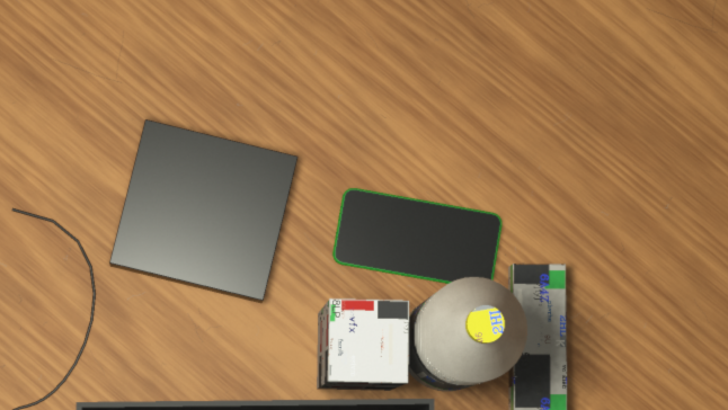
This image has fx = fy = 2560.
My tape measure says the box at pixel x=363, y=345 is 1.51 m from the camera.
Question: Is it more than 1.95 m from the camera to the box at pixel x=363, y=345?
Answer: no

